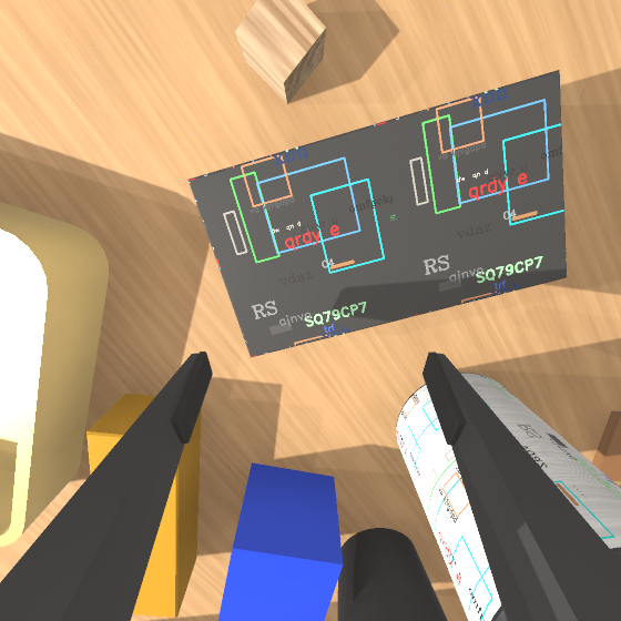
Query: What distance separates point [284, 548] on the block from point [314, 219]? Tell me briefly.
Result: 16 centimeters
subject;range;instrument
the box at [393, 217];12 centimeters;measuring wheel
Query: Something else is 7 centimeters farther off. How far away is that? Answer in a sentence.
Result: Going by the figure you gave, it's 19 centimeters.
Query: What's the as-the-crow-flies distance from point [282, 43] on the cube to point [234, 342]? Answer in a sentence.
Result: I get 13.3 centimeters.
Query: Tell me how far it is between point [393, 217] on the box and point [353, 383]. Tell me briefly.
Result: Straight line: 9.9 centimeters.
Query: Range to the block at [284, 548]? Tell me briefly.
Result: 15.1 centimeters.
